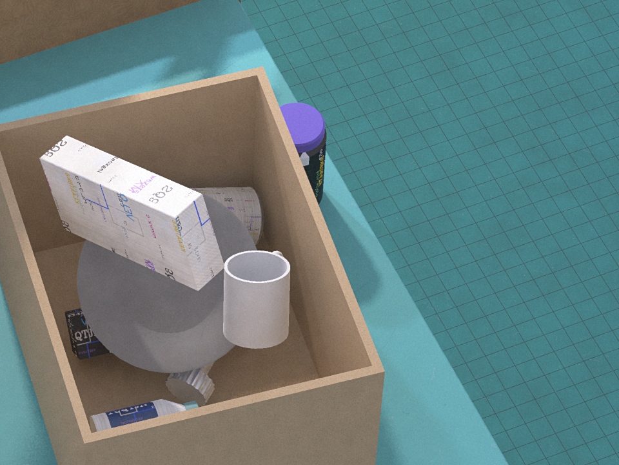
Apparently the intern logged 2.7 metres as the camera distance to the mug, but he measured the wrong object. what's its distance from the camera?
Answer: Approximately 3.01 metres.
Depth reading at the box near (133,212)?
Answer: Approximately 2.97 metres.
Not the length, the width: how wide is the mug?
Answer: Approximately 0.07 metres.
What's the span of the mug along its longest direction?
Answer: Approximately 0.1 metres.
